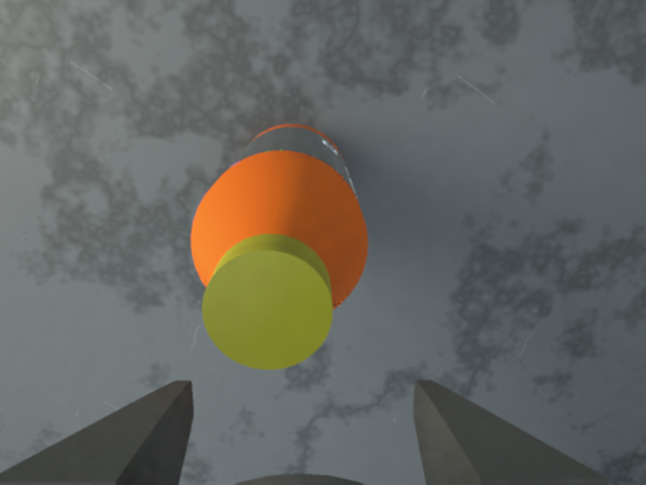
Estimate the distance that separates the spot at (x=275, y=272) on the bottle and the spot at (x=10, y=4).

~22.2 centimeters

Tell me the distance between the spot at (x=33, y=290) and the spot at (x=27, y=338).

~3 centimeters

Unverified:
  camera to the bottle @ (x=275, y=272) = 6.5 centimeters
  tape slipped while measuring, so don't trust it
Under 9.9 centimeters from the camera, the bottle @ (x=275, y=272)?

No

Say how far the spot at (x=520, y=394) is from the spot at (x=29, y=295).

~28.6 centimeters

